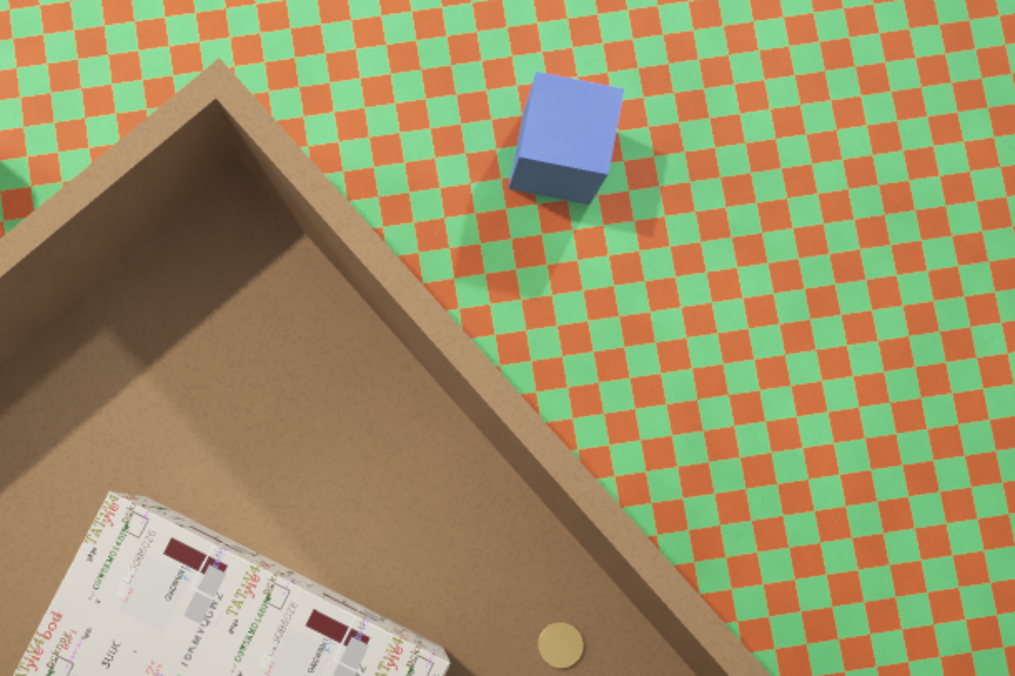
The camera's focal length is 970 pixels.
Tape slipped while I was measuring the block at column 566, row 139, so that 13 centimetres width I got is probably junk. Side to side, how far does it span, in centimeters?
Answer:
4.3
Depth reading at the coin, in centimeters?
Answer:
46.8
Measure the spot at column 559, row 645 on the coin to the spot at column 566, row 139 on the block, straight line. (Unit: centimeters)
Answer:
23.9
